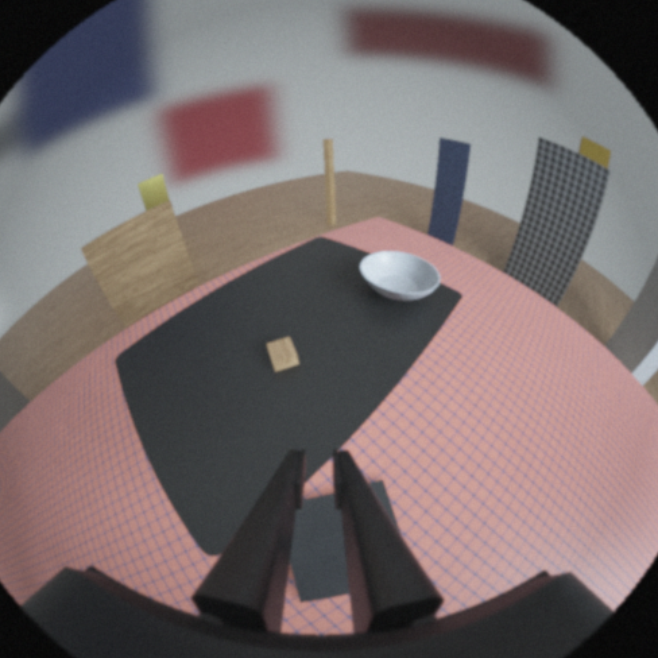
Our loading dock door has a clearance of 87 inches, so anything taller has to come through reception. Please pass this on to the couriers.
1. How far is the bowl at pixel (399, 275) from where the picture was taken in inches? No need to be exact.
16 inches
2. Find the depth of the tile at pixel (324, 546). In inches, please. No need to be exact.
6 inches
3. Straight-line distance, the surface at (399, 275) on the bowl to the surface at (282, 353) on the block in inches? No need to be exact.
10 inches
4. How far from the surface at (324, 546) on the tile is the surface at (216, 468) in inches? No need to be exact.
5 inches
